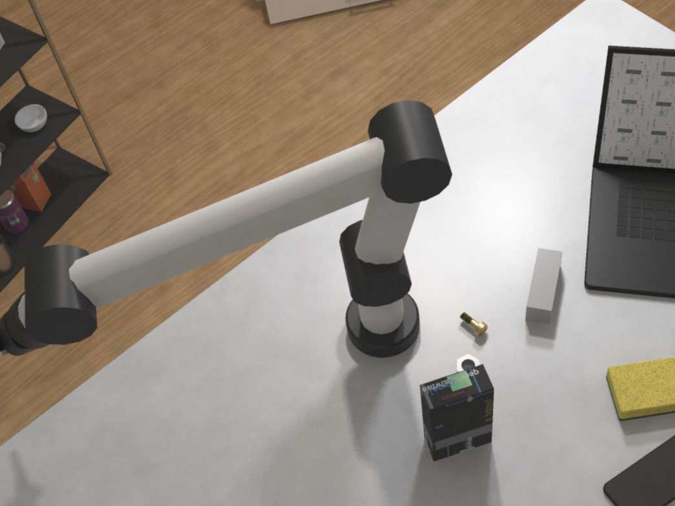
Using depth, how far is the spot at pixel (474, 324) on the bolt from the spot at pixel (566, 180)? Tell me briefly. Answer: Roughly 1.1 ft in a straight line.
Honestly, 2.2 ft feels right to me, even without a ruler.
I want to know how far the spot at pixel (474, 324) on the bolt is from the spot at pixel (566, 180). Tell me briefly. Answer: 1.1 ft or so.
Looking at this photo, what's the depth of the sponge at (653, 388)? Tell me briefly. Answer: Its depth is about 4.9 ft.
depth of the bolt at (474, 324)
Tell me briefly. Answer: Estimated at 5.2 ft.
